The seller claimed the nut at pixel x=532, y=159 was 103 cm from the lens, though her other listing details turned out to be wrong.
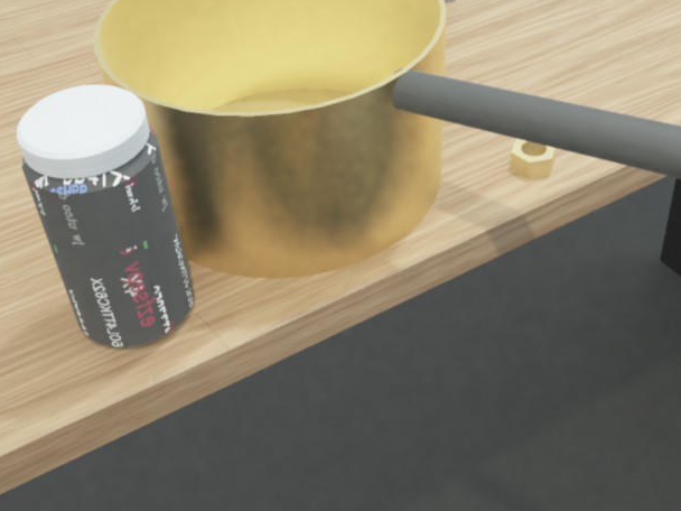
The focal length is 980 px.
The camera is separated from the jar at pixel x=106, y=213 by 46 cm.
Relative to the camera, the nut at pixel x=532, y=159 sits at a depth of 60 cm.
